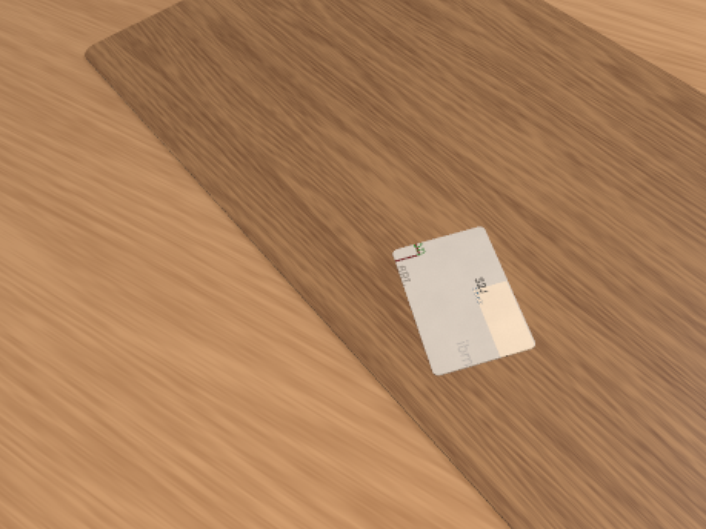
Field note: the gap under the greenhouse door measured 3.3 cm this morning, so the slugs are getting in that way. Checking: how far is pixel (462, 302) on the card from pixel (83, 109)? around 31.7 cm
